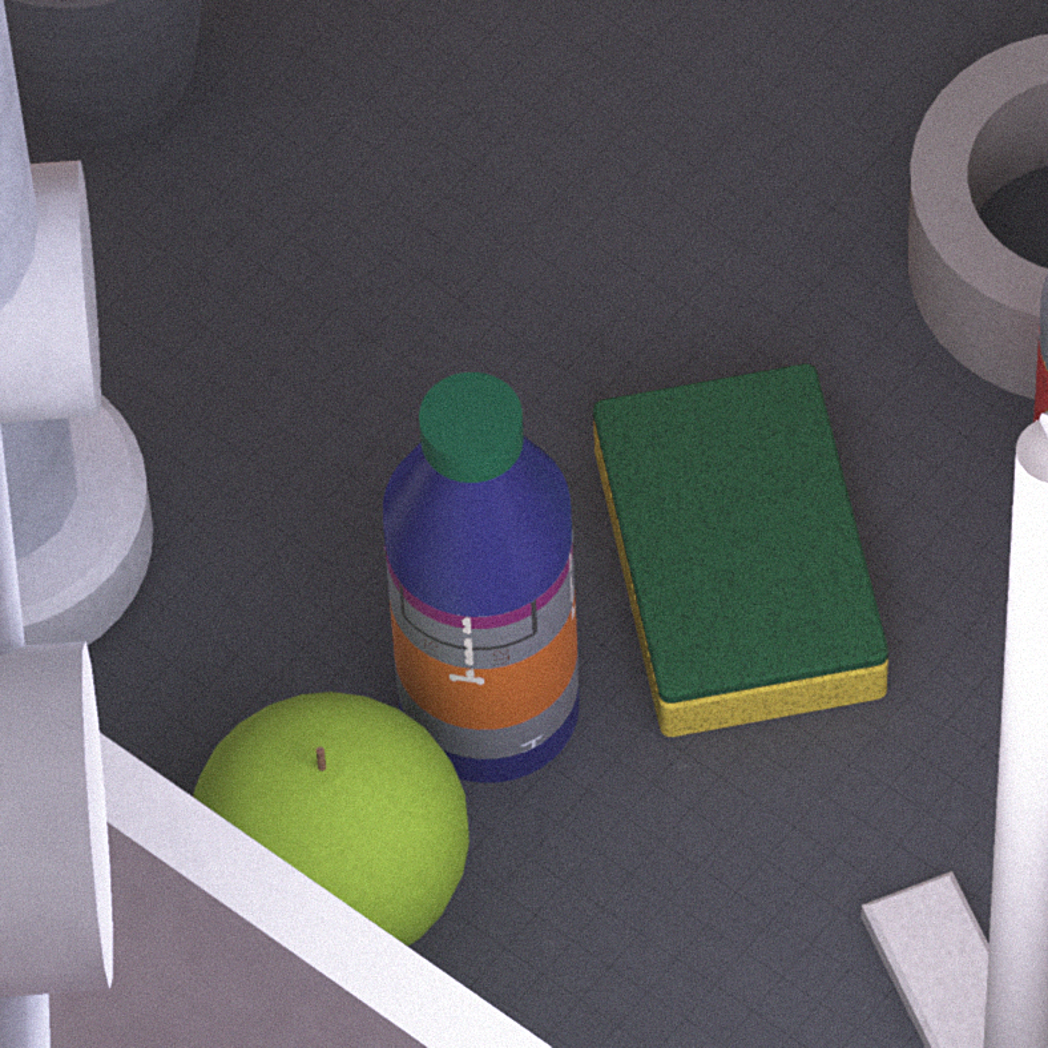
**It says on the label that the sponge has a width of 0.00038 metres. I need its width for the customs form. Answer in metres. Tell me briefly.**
0.00038 metres can't be right. It looks like about 0.07 metres.

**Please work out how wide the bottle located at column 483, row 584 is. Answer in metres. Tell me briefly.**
I'd estimate 0.06 metres.

